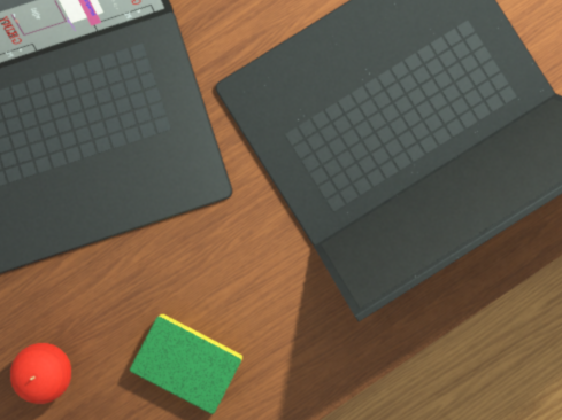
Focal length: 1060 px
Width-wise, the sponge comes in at 0.08 m.
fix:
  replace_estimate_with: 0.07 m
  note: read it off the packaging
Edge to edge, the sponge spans 0.07 m.
